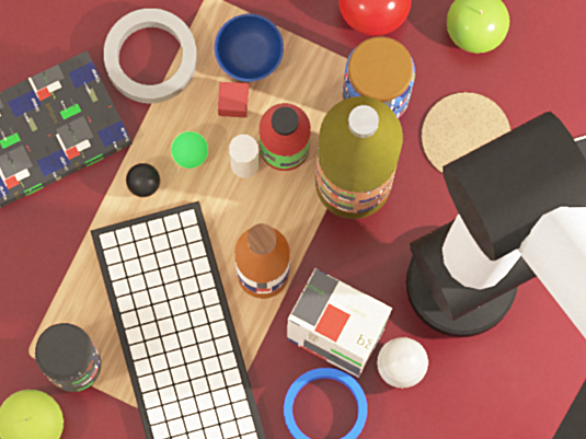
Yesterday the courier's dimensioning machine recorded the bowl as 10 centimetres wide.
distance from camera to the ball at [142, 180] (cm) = 312
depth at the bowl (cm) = 319
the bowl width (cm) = 10
